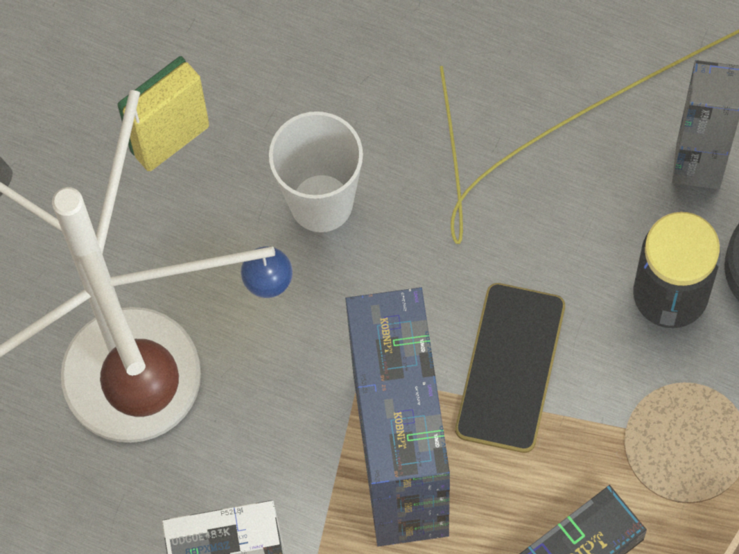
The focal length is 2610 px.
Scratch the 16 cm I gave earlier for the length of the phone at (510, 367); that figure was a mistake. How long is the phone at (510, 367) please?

14 cm

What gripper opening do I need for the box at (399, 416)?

6 cm

